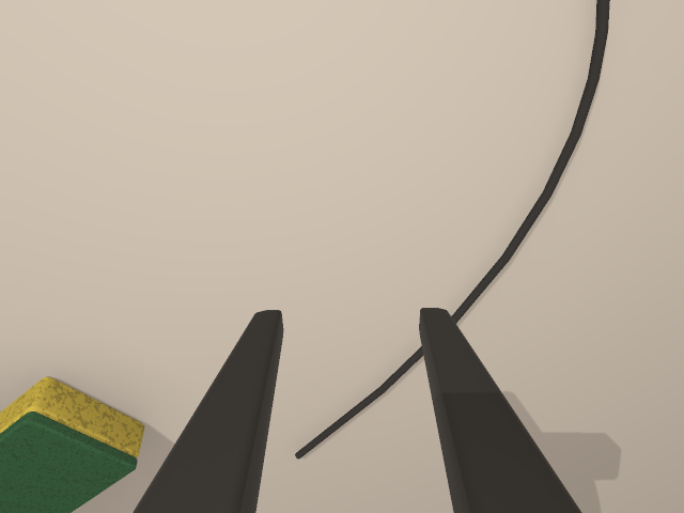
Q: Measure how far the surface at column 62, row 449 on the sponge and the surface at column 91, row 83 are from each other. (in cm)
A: 16.2
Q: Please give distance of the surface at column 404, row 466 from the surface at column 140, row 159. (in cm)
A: 25.3
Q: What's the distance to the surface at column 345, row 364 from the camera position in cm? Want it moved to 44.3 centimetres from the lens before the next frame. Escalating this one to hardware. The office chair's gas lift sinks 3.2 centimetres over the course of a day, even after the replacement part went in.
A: 25.2
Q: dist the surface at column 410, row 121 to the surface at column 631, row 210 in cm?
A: 12
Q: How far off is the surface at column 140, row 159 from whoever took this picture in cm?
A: 17.4
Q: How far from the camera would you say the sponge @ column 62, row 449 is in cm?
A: 21.6
